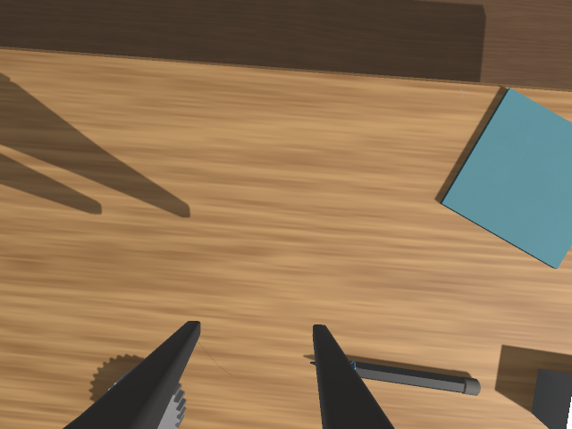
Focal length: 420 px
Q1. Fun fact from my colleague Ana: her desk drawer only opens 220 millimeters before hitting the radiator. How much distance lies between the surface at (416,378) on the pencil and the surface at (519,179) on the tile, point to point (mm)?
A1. The distance is about 111 millimeters.

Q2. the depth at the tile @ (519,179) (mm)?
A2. The camera is 206 millimeters from the tile @ (519,179).

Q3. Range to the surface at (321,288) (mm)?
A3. 214 millimeters.

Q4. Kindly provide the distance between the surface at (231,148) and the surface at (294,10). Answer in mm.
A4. I'd say 884 millimeters.

